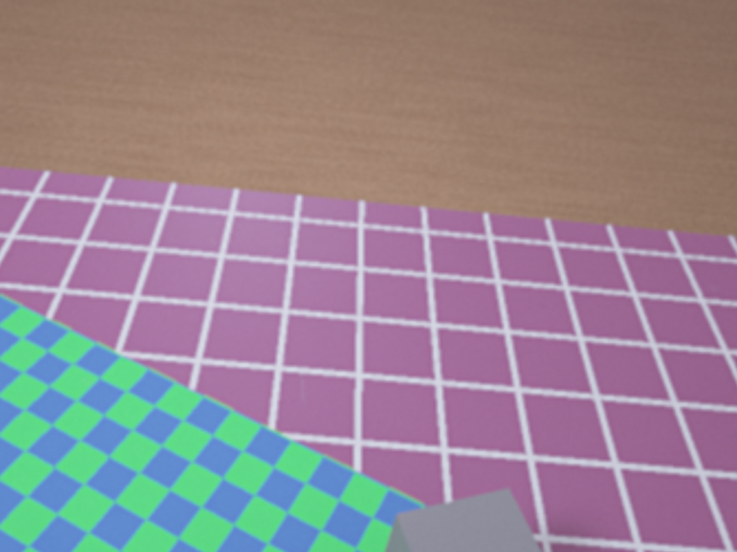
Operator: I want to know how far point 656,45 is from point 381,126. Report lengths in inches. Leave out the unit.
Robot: 48.9
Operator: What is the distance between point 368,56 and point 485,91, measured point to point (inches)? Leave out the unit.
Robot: 15.6
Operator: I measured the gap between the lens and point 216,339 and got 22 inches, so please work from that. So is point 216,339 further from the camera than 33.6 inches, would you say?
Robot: No.
